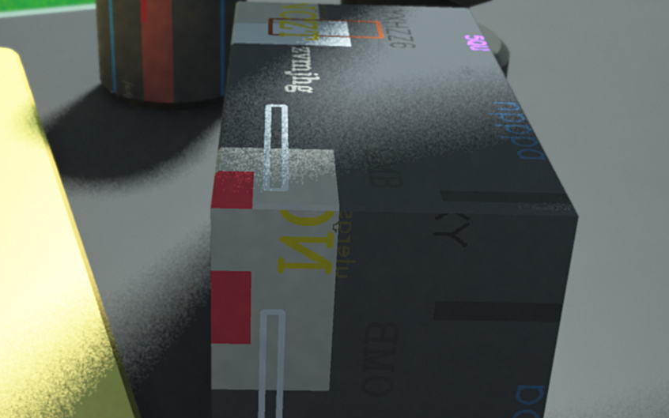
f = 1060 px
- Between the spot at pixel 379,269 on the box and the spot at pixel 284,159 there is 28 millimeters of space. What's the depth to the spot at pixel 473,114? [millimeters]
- about 220 millimeters
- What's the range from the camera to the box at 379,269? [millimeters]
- about 187 millimeters
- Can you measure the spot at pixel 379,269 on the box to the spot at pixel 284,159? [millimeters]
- 28 millimeters
